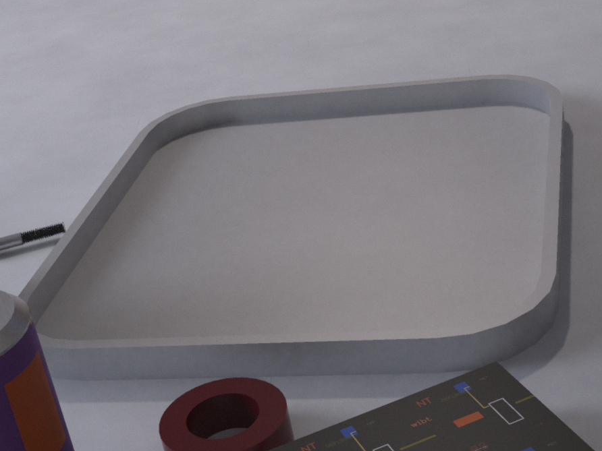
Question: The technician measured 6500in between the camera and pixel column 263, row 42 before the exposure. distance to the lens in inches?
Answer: I think there's been a mix-up: it looks like 39.7in, not 6500in.

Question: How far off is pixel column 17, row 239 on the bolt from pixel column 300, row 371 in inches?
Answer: 9.7in

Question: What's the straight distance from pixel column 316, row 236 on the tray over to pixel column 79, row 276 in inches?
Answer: 5.4in

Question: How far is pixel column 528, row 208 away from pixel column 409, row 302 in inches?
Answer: 4.2in

